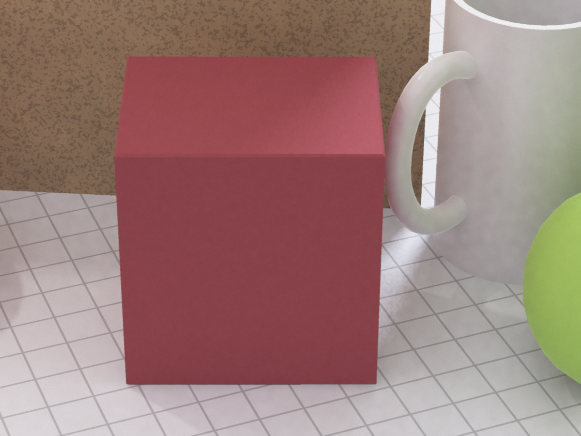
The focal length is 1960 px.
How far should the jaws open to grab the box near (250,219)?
~0.088 meters
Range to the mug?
~0.713 meters
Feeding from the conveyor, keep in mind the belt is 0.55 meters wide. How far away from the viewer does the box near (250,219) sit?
~0.655 meters
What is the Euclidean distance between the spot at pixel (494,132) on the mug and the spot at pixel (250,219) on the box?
~0.11 meters
